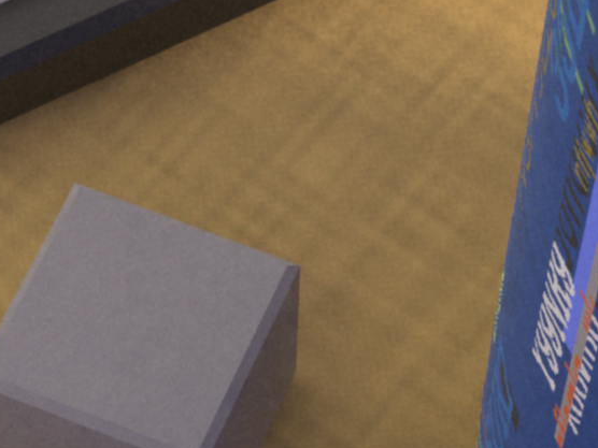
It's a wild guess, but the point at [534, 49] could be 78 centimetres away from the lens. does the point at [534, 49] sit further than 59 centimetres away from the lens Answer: no
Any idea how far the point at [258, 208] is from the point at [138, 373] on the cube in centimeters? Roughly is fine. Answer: ~5 centimetres
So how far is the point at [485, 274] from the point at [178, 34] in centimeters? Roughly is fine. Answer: ~5 centimetres
